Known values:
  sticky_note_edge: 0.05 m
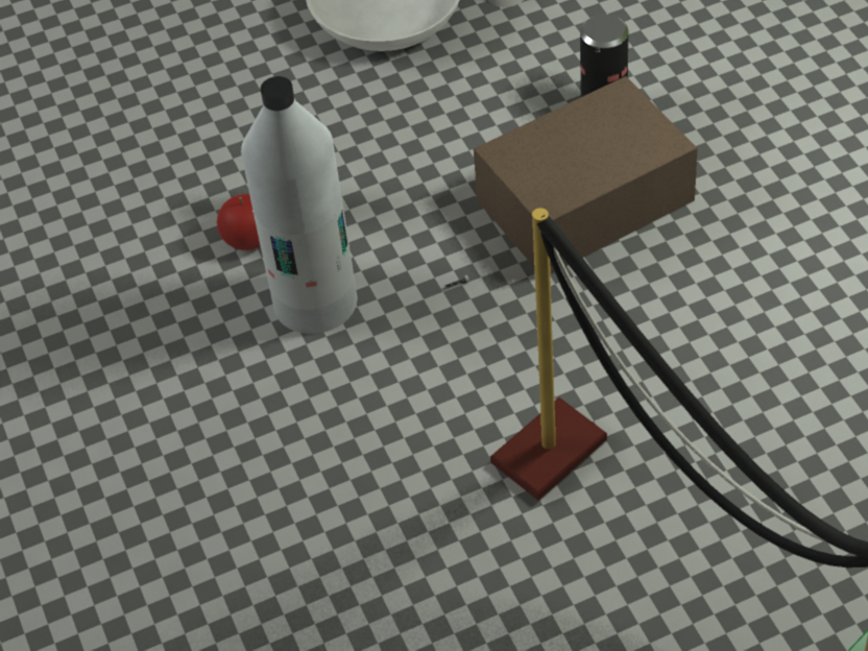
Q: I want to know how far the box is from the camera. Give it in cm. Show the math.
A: Real size: about 15.5 cm
Edges: (556, 110), (618, 239)
Size in pixels = sqrt((618 - 556)^2 + (239 - 110)^2) = 143 px
Focal length: about 1860 px
Depth = focal length * real size / size in pixels = 1860 * 15.5 / 143 = 201.6 cm
